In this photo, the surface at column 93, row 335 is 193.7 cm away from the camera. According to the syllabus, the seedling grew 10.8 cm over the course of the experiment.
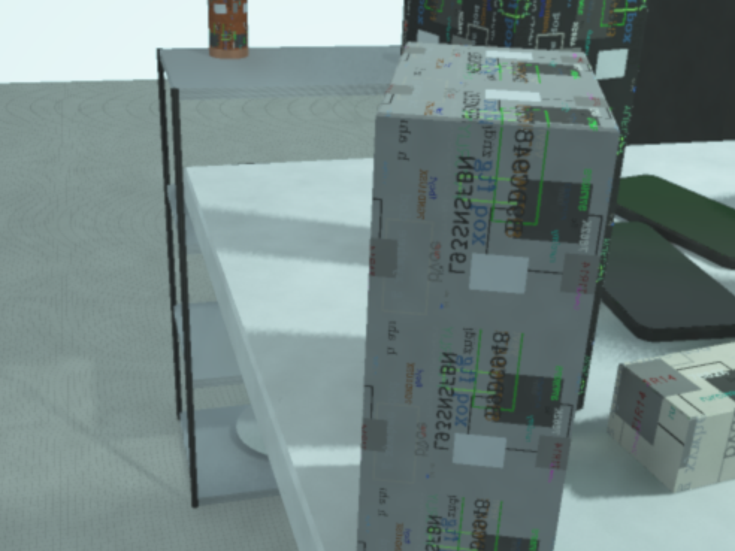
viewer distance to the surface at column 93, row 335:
193.7 cm
